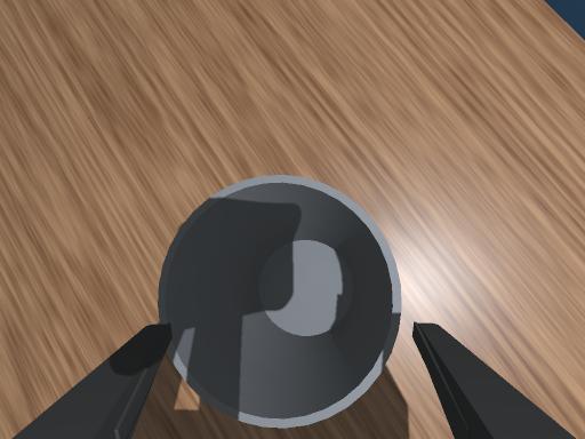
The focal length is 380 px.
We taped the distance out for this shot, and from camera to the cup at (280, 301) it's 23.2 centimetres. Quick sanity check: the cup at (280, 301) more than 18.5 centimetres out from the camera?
yes
